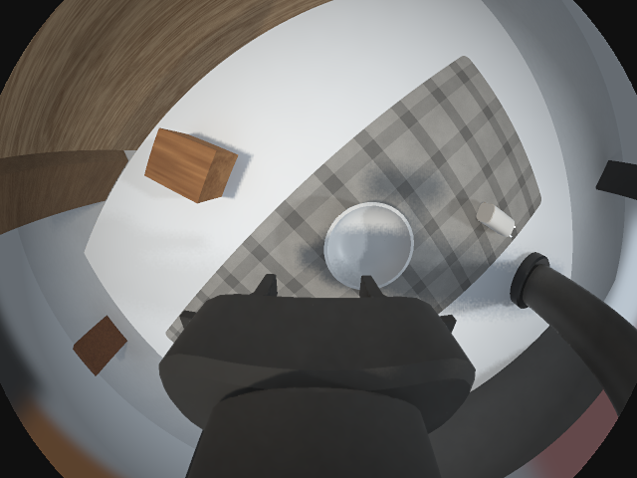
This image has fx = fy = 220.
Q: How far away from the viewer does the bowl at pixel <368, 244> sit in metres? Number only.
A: 0.206
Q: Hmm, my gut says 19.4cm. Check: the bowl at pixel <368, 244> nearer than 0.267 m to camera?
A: yes
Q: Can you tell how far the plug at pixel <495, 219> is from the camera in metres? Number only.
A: 0.174
